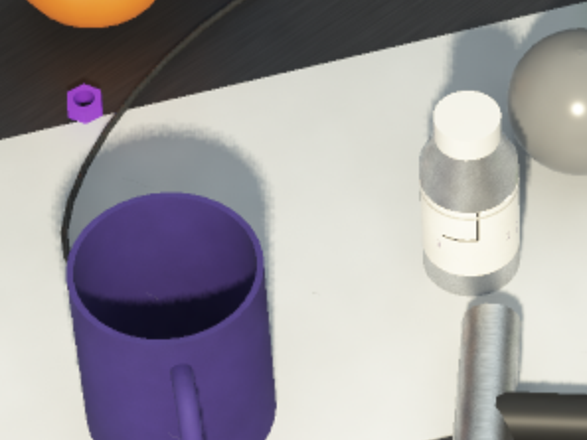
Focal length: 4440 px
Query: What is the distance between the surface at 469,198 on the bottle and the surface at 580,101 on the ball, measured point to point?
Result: Around 0.08 m.
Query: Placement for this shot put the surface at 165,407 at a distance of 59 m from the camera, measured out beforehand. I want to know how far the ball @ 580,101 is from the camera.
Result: About 2.03 m from the camera.
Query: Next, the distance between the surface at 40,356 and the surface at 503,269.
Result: Around 0.21 m, point to point.
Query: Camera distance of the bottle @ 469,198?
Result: Around 1.98 m.
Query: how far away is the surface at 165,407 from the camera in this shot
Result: That 59 m doesn't fit this picture. I'd estimate 1.93 m.
